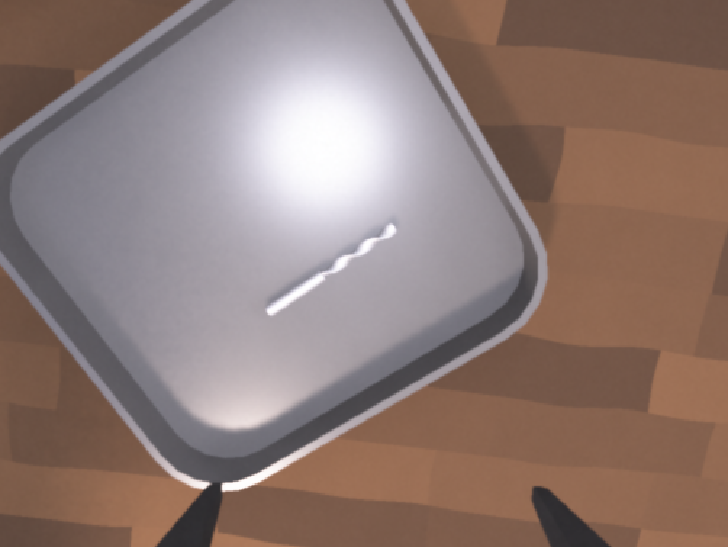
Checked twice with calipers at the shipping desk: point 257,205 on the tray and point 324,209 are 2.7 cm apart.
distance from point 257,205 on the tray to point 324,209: 2.7 cm.
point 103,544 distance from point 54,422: 6.5 cm.
